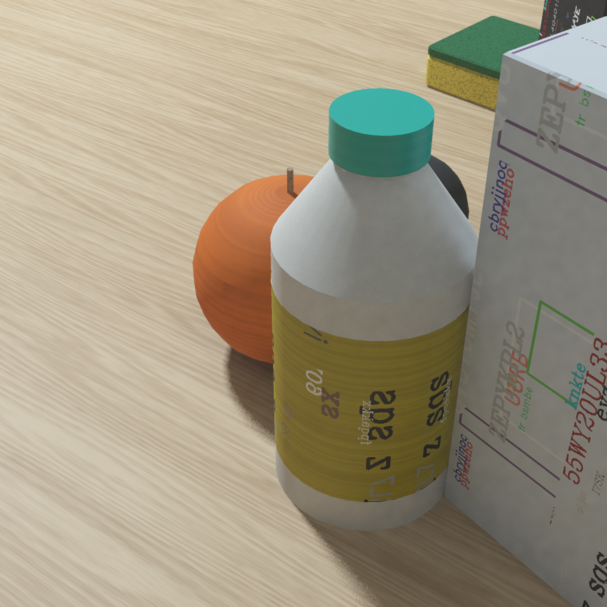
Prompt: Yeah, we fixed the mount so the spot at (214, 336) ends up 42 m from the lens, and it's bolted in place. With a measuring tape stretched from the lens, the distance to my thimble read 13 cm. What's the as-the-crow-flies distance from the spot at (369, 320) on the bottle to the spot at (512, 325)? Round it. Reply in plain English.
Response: About 4 cm, straight-line.

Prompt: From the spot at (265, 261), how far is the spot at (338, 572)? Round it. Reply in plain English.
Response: Roughly 11 cm.

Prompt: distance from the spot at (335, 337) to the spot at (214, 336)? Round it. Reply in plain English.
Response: Around 14 cm.

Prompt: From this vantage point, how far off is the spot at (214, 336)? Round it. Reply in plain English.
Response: I think there's been a mix-up: it looks like 42 cm, not 42 m.

